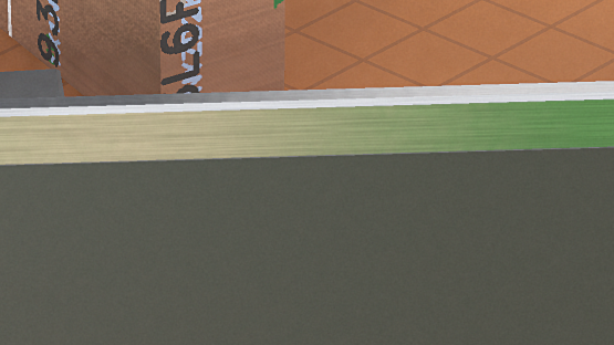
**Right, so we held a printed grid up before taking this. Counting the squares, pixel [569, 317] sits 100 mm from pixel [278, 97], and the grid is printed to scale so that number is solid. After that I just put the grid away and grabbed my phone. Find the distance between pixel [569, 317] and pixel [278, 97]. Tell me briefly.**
Straight line: 100 mm.

